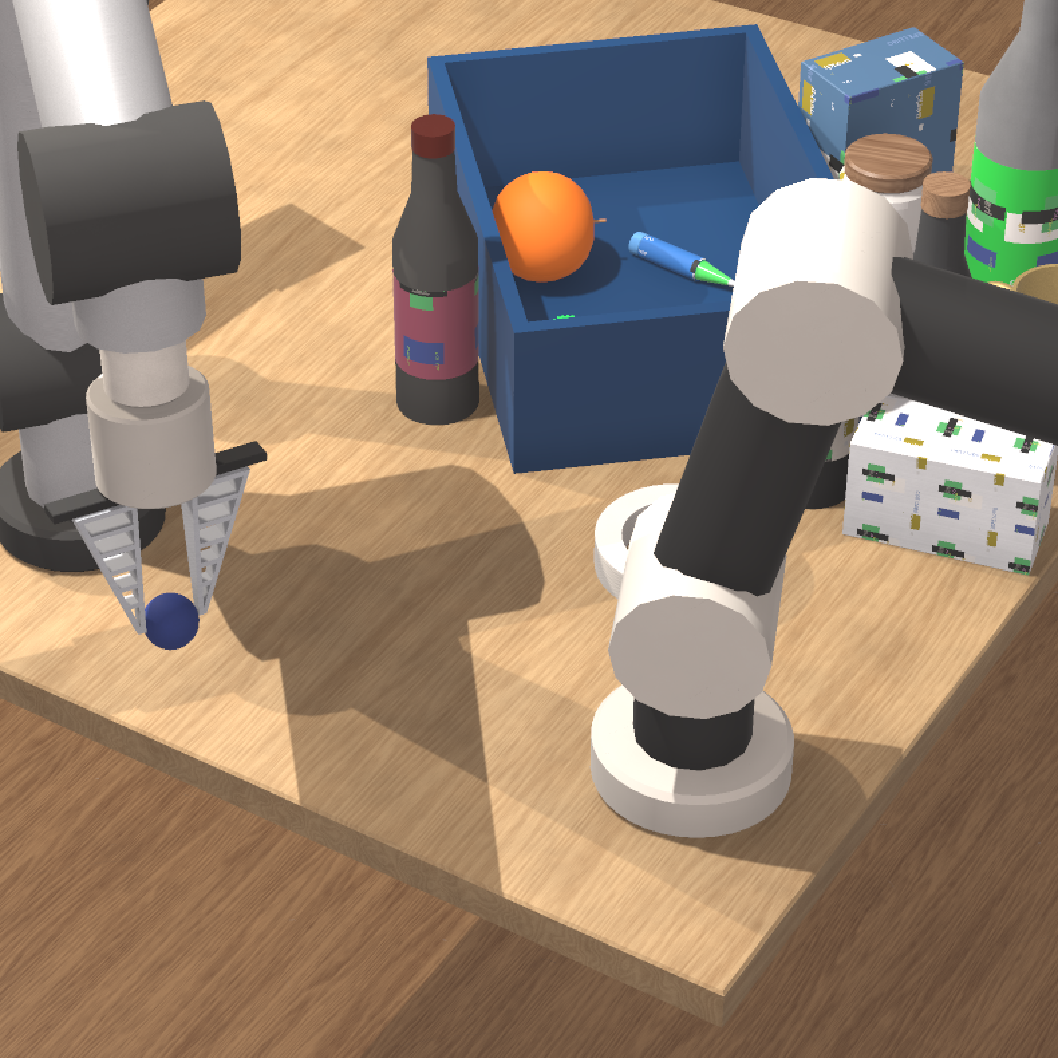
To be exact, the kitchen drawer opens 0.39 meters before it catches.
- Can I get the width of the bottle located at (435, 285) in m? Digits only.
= 0.06
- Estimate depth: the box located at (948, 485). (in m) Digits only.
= 1.98
